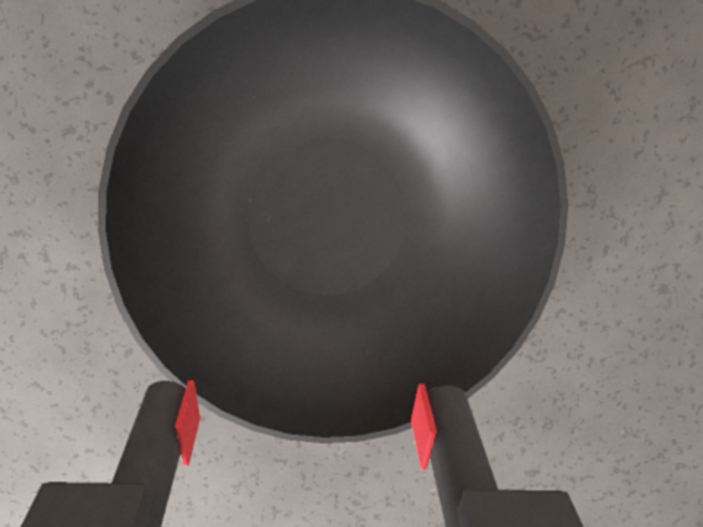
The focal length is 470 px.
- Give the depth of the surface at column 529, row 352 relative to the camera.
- 264 mm.
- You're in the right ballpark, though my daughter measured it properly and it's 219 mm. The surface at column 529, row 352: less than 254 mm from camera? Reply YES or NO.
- YES.
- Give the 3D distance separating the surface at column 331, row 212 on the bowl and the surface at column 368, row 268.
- 28 mm.
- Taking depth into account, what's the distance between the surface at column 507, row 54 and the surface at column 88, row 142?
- 155 mm.
